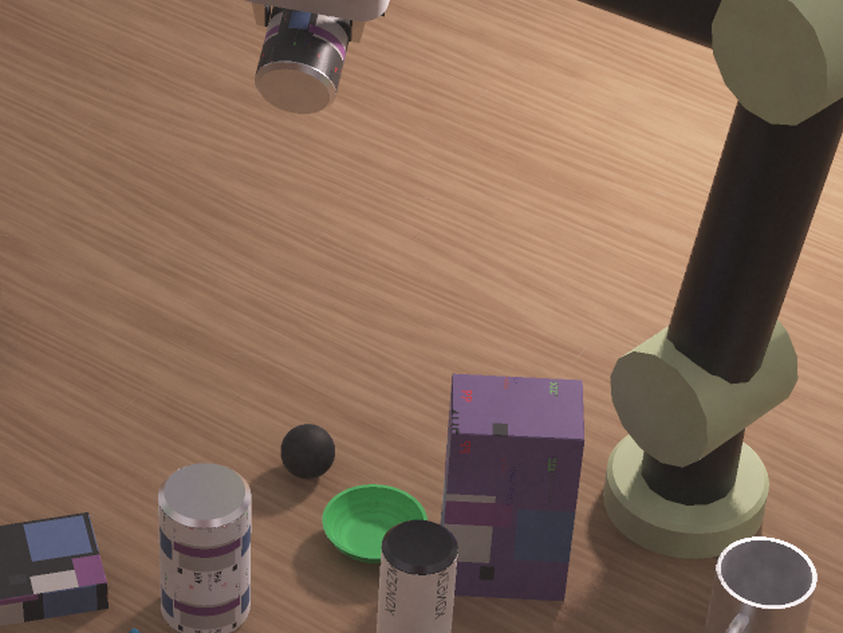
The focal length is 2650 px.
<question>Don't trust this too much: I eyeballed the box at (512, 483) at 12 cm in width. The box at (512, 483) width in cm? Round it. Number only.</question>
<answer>10</answer>
